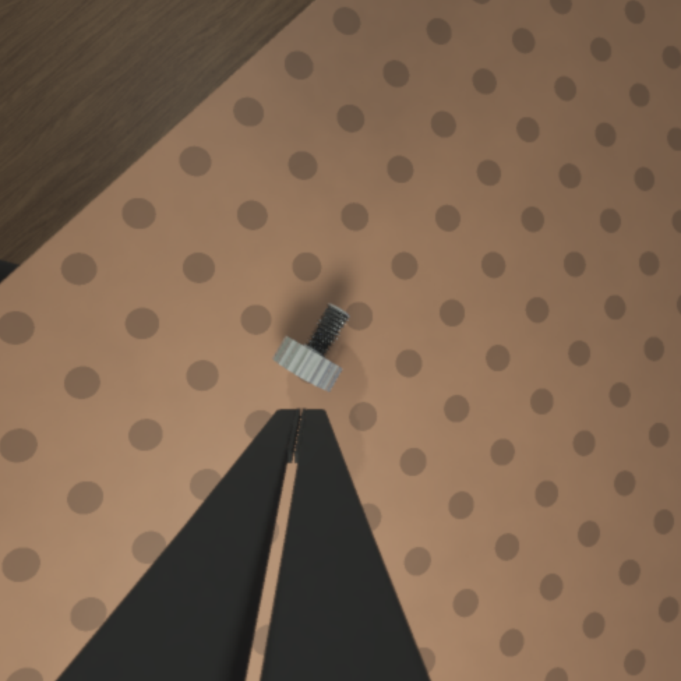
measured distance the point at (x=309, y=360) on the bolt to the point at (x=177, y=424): 11.6 cm
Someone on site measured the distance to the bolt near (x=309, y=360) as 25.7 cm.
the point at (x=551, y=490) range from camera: 34.7 cm
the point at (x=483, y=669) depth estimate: 34 cm
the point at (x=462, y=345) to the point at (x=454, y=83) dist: 24.7 cm
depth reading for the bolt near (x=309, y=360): 25.7 cm
